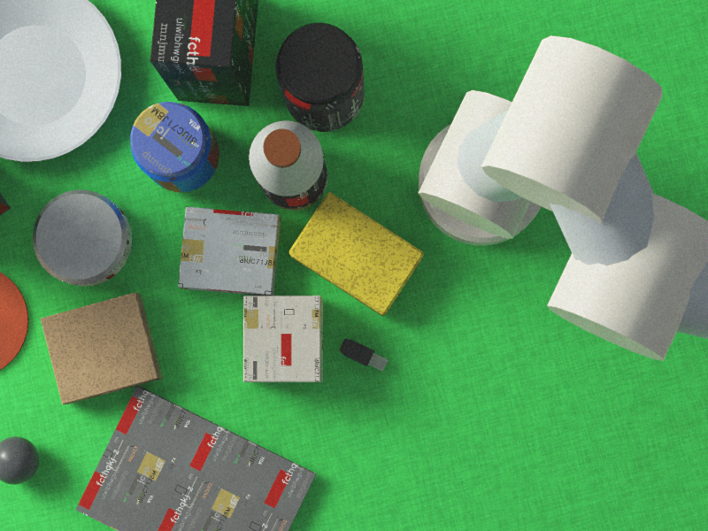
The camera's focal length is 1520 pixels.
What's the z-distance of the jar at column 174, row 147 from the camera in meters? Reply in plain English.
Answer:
Seen from the camera, the jar at column 174, row 147 lies at a depth of 1.3 meters.
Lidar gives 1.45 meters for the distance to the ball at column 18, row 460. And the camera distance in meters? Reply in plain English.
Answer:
Measured from the camera, the ball at column 18, row 460 is 1.45 meters away.
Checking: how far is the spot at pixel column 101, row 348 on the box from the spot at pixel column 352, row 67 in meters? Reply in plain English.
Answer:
Taking depth into account, the spot at pixel column 101, row 348 on the box and the spot at pixel column 352, row 67 are 0.37 meters apart.
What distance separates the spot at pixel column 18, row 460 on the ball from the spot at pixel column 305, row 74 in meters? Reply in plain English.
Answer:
The straight-line distance between the spot at pixel column 18, row 460 on the ball and the spot at pixel column 305, row 74 is 0.46 meters.
